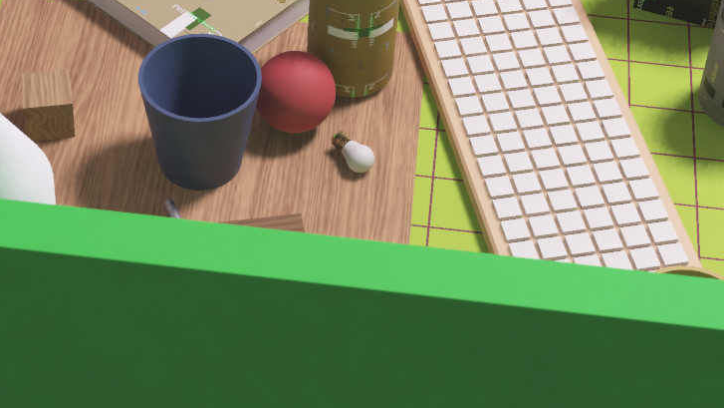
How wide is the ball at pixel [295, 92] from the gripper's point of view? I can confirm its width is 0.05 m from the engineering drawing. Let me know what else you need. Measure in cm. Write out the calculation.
True size = 5.0 cm (your figure)
No estimate is needed, so the answer is 5.0 cm.
